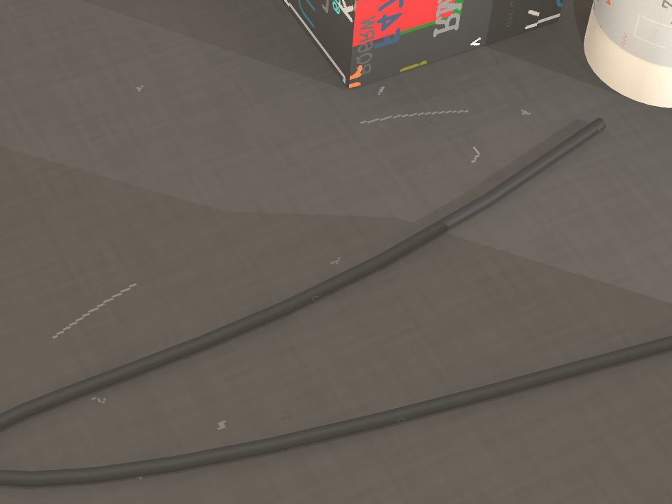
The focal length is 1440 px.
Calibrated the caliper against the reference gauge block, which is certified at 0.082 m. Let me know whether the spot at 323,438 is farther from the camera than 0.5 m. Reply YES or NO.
NO
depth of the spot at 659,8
Relative to the camera, the spot at 659,8 sits at a depth of 0.384 m.
